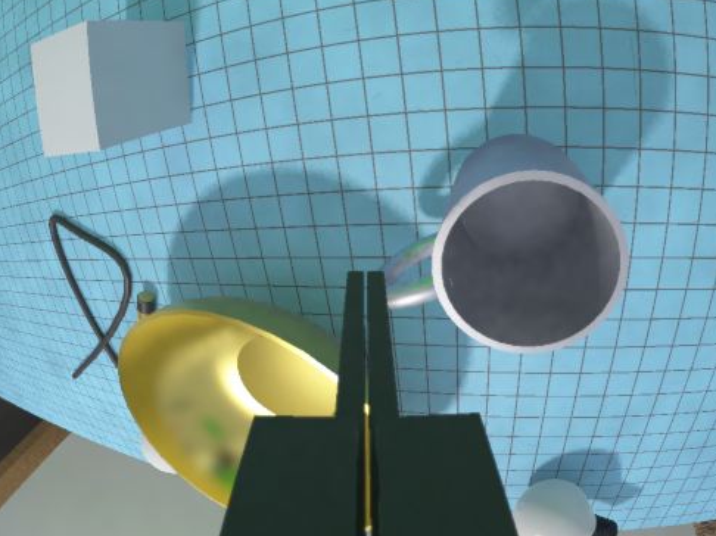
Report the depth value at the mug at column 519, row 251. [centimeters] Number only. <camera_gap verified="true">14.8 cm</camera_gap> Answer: 14.8
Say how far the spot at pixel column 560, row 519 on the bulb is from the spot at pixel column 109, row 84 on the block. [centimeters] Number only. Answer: 25.6
